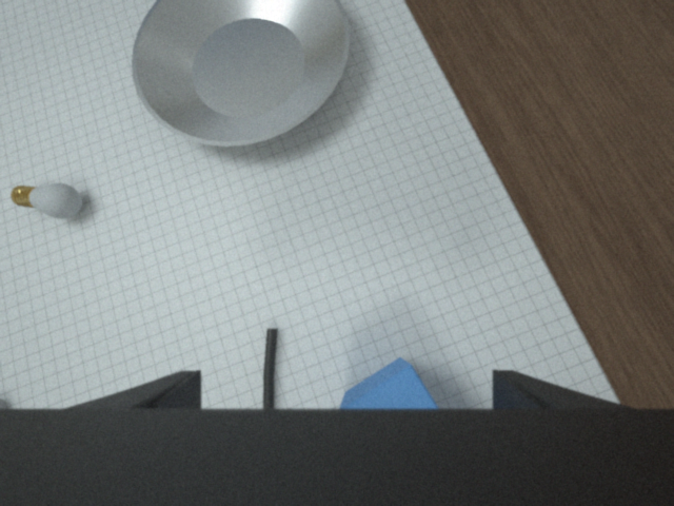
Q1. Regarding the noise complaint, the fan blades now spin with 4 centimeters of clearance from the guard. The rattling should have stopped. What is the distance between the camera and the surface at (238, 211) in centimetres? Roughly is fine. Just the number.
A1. 23

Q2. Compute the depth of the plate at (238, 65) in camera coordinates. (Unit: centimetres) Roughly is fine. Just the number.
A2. 25

